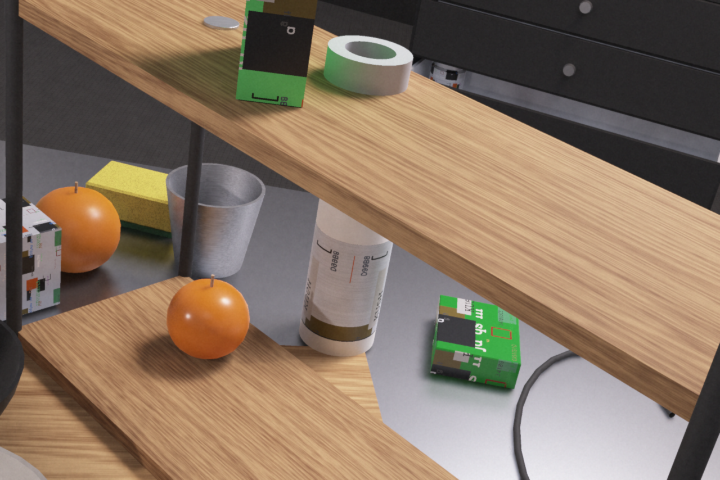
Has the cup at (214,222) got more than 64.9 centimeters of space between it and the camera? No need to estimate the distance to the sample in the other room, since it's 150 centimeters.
Yep.
